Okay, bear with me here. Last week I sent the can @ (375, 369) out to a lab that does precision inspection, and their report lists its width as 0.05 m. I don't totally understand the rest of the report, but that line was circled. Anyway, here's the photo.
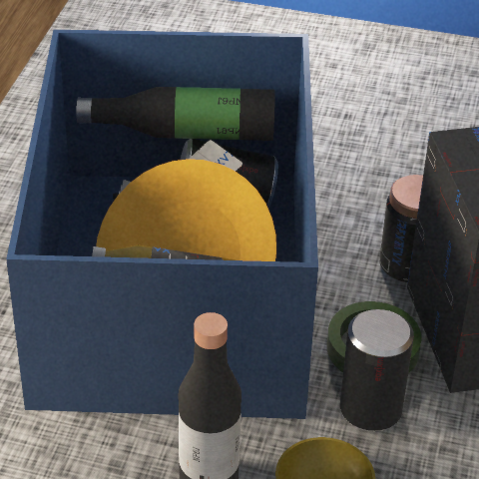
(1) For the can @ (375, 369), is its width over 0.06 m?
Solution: No
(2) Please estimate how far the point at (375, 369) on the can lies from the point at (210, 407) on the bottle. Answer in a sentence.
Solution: It comes to 0.15 m.
